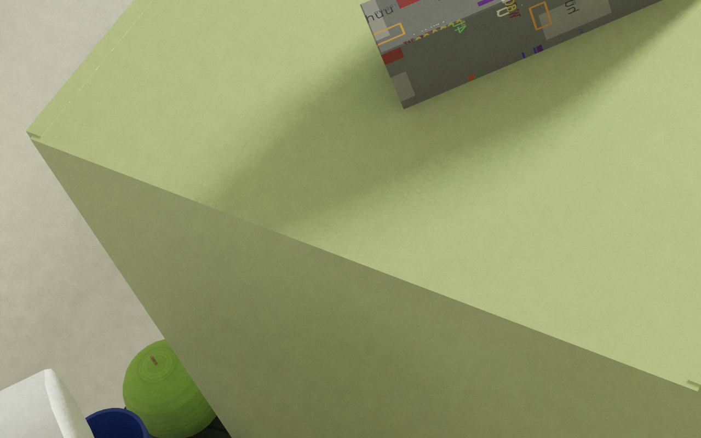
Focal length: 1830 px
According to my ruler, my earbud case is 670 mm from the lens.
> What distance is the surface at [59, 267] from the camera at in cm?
Around 286.3 centimetres
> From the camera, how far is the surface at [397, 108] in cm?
Around 99.3 centimetres
